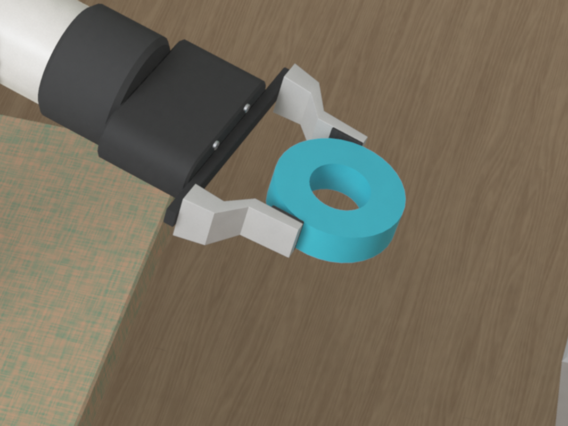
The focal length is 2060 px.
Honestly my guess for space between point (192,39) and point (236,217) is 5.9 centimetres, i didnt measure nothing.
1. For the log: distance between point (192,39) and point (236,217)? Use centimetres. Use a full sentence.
Going straight from point (192,39) to point (236,217) covers 185.7 centimetres.
